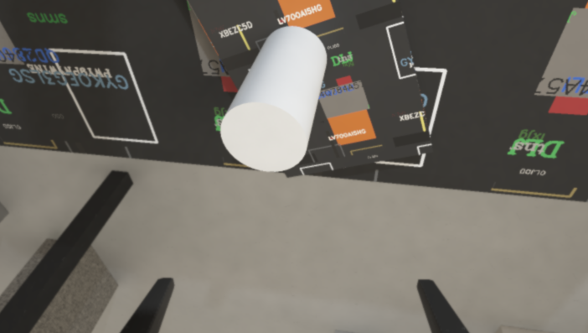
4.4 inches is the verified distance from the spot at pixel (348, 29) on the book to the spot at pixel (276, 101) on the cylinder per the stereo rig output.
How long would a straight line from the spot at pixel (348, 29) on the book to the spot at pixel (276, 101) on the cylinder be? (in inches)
4.4 inches
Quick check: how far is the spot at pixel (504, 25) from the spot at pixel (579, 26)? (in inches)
2 inches
